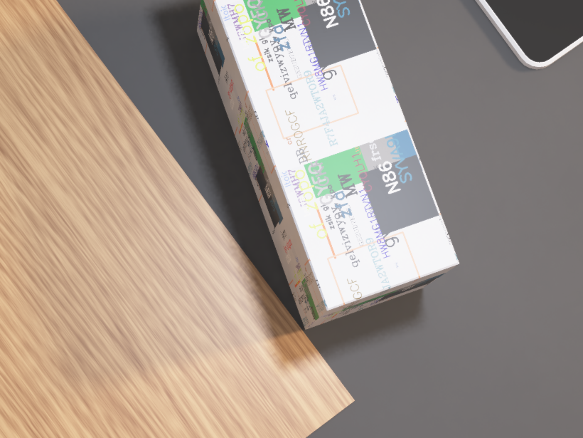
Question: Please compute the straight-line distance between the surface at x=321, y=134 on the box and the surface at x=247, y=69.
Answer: 4.5cm

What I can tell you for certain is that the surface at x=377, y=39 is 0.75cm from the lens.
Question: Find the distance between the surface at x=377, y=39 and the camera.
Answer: I think there's been a mix-up: it looks like 86.2cm, not 0.75cm.

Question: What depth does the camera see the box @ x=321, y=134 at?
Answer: 75.2cm

